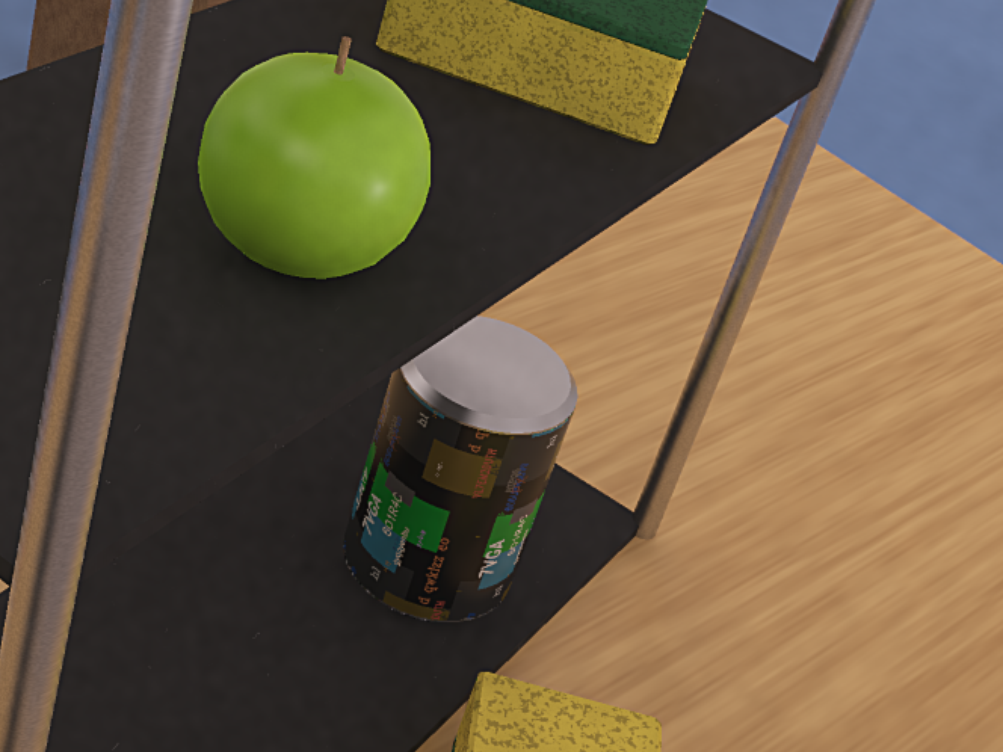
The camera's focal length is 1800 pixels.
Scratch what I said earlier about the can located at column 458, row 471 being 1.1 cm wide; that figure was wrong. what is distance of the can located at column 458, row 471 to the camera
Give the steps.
Actual size ~ 7.2 cm
Endpoints: (373, 438), (541, 499)
Size in the image = sqrt((541 - 373)**2 + (499 - 438)**2) = 179 px
Depth = focal length * actual size / size in the image = 1800 * 7.2 / 179 = 72.4 cm
